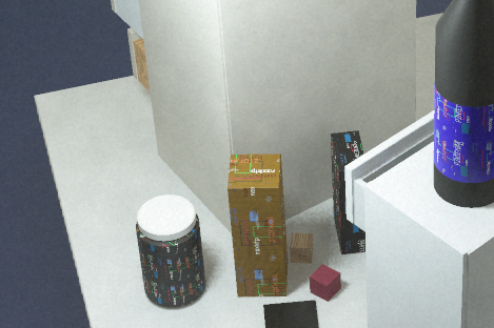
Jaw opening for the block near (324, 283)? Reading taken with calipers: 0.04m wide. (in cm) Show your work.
True size = 4.0 cm (given)
No estimate is needed, so the answer is 4.0 cm.
